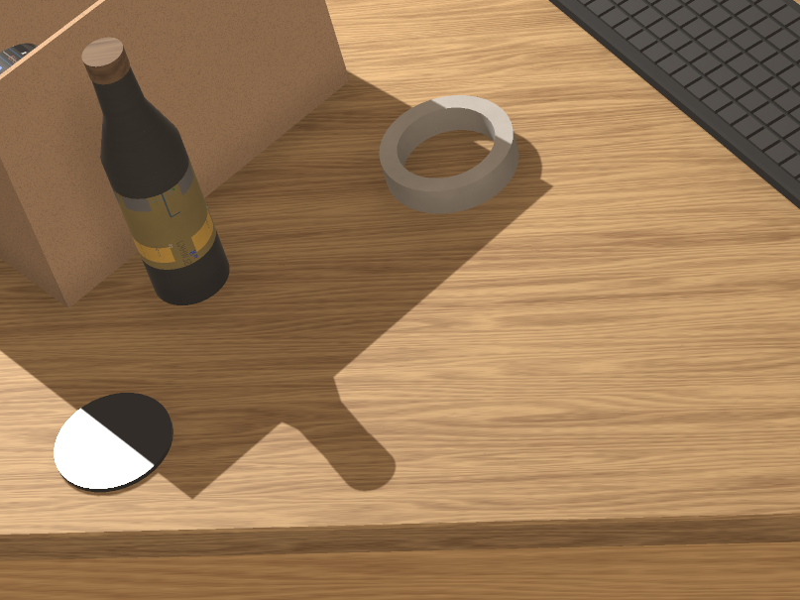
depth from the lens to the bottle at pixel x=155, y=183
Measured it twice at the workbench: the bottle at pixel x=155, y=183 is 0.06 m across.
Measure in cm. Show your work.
Actual span = 6.0 cm (given)
Edge pixels: (111, 186), (187, 155)
Apparent span = √((187 − 111)² + (186 − 155)²) = 82 px
Focal length ≈ 2480 px
Depth = focal length × actual span / apparent span = 2480 × 6.0 / 82 = 181.5 cm
